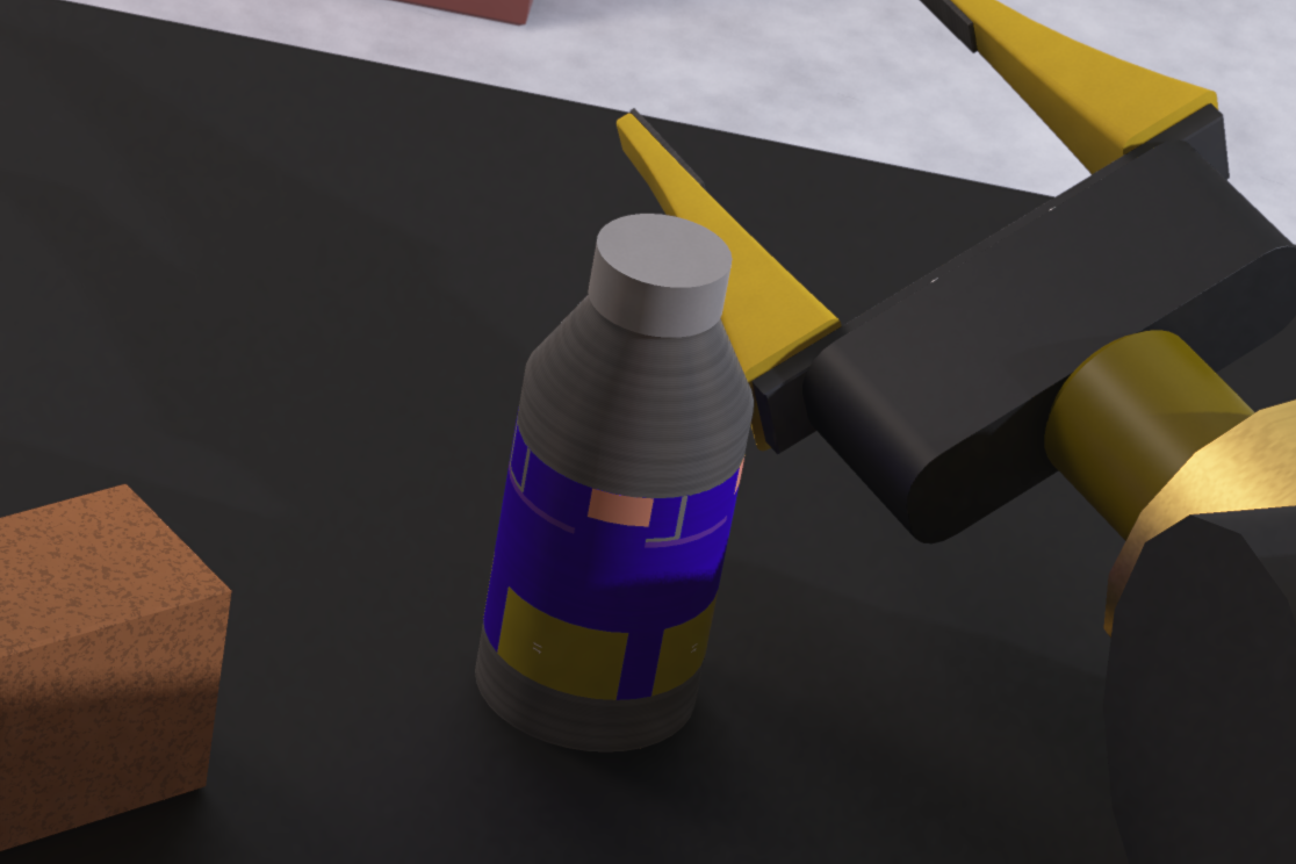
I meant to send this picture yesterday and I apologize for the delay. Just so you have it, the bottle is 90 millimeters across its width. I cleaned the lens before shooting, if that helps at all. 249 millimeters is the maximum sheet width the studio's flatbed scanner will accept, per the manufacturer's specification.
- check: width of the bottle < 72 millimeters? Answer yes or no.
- no
